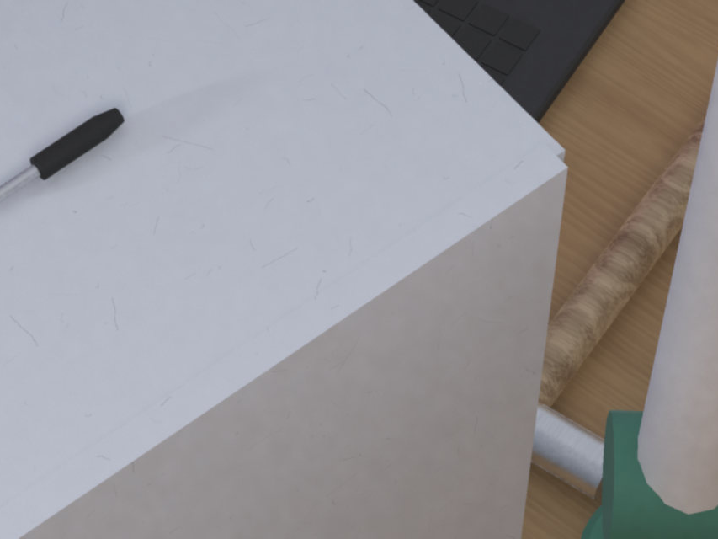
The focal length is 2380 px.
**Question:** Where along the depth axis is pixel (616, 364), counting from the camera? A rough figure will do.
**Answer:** 118 cm

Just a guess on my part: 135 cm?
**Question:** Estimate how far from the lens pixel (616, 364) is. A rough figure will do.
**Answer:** 118 cm

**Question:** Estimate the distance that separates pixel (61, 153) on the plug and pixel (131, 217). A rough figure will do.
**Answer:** 3 cm

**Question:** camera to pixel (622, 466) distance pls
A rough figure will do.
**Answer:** 99 cm

